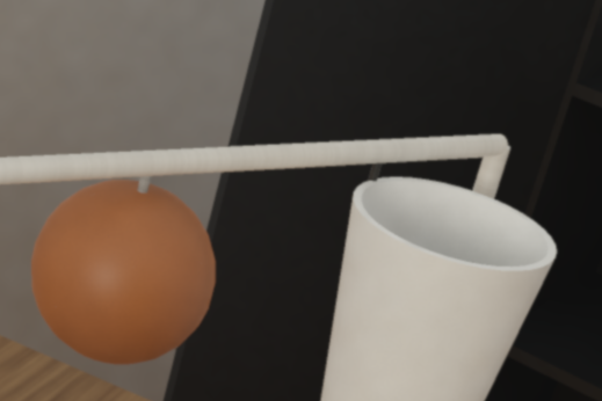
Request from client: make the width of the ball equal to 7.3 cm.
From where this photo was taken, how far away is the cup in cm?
62
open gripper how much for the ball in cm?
6.4
